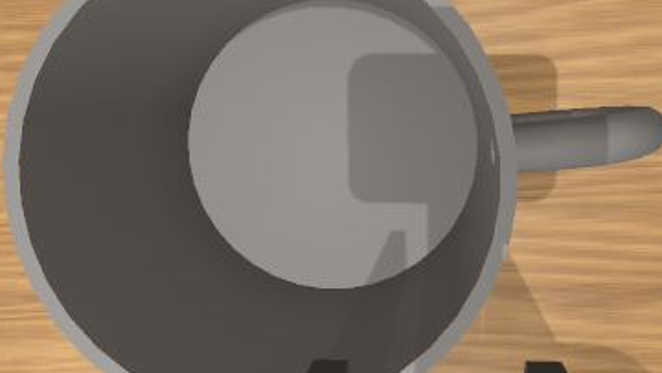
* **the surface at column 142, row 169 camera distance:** 0.208 metres.
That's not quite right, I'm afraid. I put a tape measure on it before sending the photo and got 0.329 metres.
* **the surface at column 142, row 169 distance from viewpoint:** 0.329 metres.
